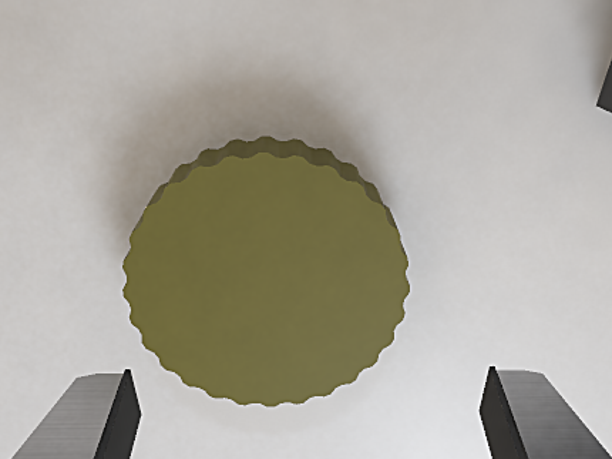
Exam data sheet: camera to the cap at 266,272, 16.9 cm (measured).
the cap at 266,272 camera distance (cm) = 16.9
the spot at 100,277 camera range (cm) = 18.7
